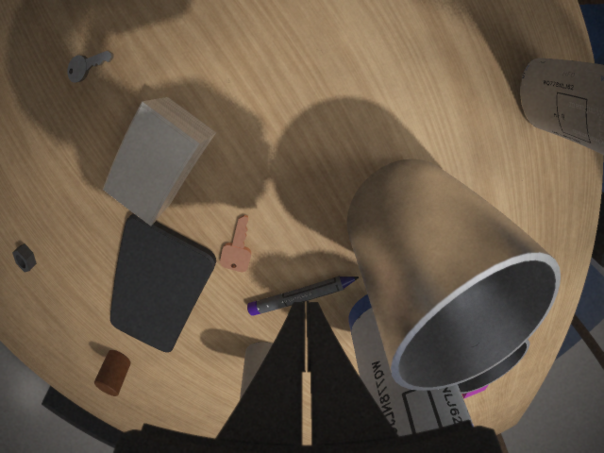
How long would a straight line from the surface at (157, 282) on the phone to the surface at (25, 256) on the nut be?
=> 0.167 m
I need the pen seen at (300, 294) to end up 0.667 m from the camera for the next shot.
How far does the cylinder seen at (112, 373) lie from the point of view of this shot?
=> 0.223 m
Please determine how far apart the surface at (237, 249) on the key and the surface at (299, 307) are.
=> 0.082 m
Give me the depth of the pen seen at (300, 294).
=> 0.19 m
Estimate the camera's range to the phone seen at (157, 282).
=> 0.183 m
